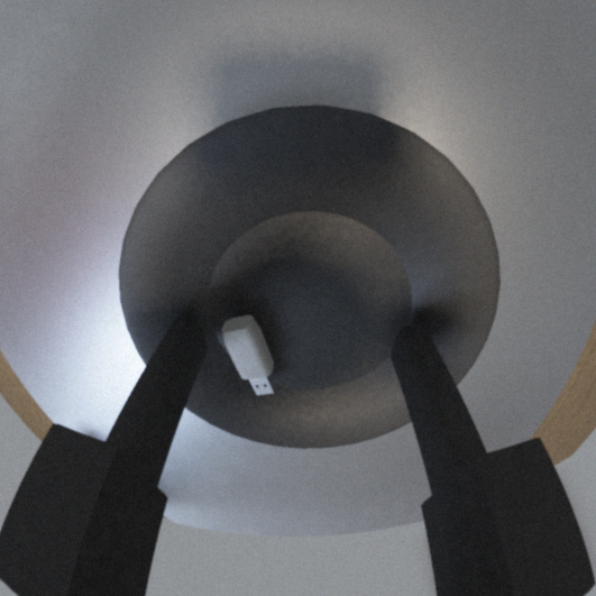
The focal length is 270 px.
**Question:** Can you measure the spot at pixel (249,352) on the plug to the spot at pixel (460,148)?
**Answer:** 4.4 inches

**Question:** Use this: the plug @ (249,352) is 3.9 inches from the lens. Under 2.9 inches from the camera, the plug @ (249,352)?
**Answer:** no

